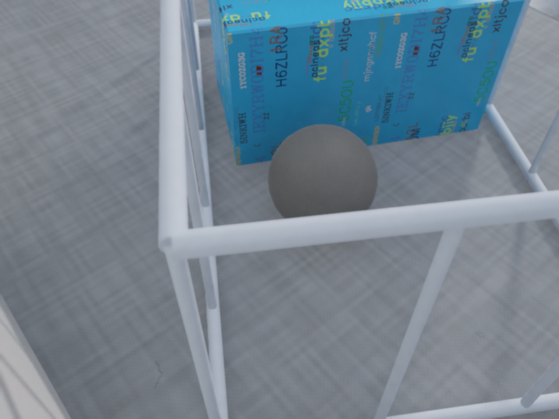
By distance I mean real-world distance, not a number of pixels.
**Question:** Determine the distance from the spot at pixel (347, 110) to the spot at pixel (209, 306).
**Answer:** 105 millimeters

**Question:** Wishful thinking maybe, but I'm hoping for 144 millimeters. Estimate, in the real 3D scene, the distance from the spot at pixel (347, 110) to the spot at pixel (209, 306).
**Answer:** 105 millimeters

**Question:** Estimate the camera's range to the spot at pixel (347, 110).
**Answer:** 236 millimeters

